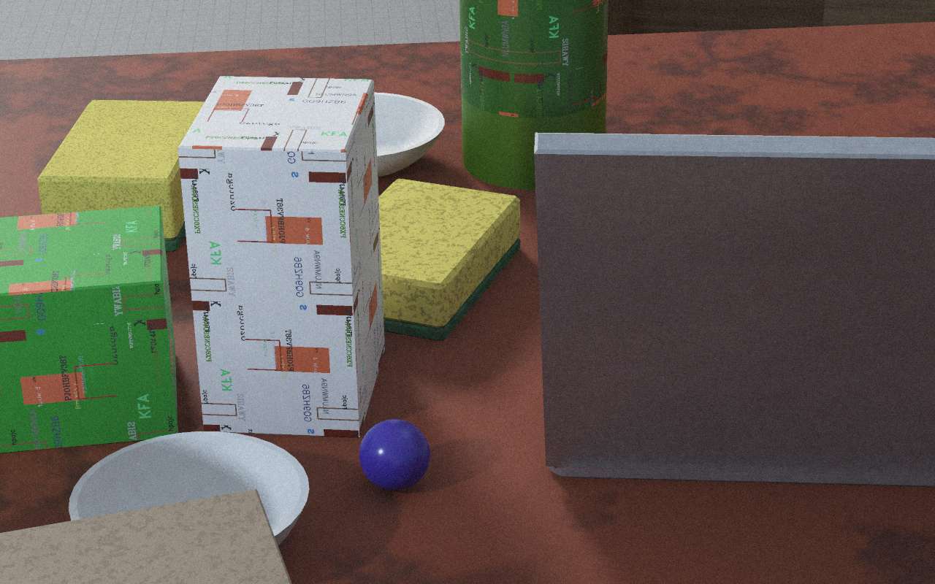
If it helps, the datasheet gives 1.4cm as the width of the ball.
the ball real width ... 1.4cm
